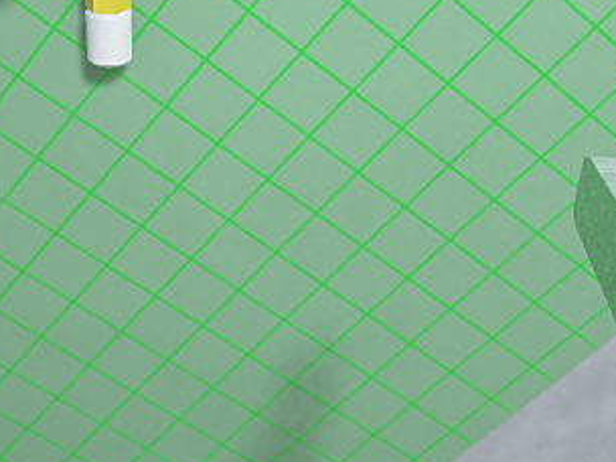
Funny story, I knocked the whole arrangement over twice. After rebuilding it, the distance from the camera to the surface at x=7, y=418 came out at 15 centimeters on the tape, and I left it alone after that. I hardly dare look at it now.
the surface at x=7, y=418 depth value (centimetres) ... 15
